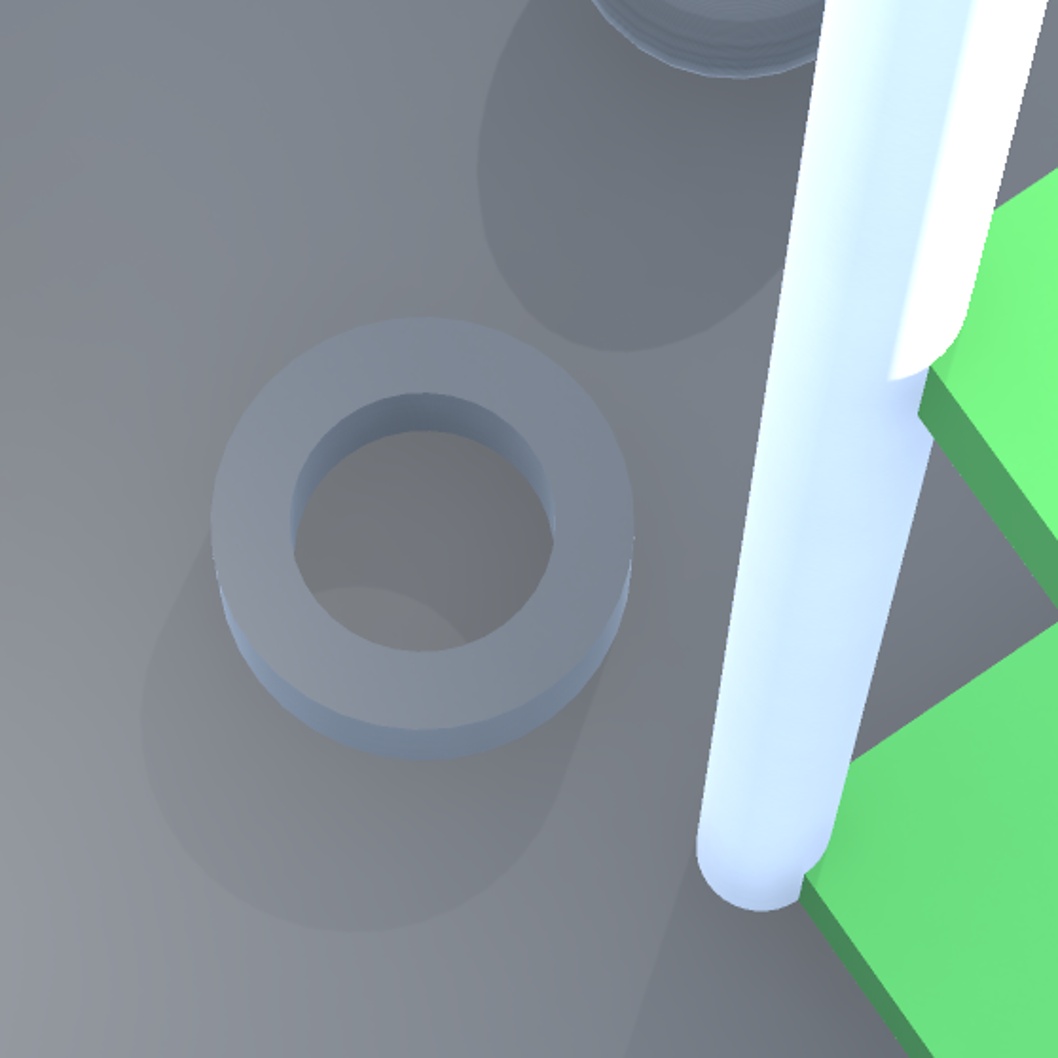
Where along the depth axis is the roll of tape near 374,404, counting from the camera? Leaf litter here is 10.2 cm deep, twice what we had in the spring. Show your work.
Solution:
Real span ≈ 5.0 cm
Edge pixels: (213, 538), (632, 538)
Apparent span = 632 − 213 = 419 px
Focal length ≈ 6720 px
Depth = focal length × real span / apparent span = 6720 × 5.0 / 419 = 80.2 cm
